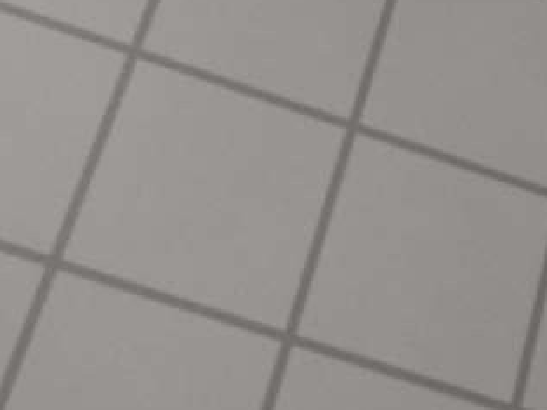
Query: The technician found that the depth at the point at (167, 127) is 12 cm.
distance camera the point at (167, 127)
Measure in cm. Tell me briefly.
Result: The answer is 12 cm.
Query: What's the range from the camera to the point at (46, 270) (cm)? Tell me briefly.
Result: The depth is 11.4 cm.
